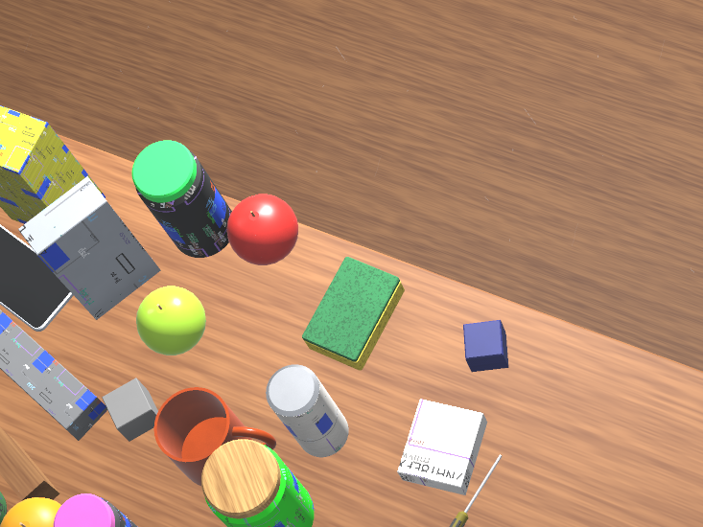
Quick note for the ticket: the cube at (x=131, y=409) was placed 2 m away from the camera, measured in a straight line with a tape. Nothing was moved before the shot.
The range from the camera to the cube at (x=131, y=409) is 2 m.
